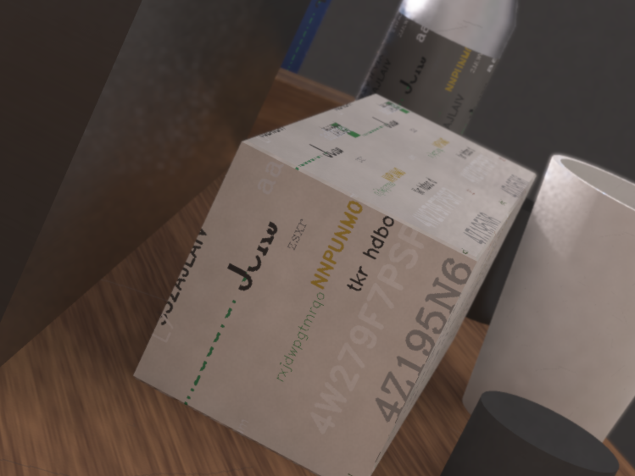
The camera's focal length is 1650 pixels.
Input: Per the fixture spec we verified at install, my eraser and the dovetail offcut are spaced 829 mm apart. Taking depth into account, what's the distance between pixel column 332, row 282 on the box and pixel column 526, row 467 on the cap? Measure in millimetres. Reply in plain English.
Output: Straight-line distance, pixel column 332, row 282 on the box to pixel column 526, row 467 on the cap: 83 mm.
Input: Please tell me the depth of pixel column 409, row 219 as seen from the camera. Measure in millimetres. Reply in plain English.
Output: The distance from the camera to pixel column 409, row 219 is 449 mm.
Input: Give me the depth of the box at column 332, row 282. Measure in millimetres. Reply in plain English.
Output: The z-distance from the camera to the box at column 332, row 282 is 451 mm.
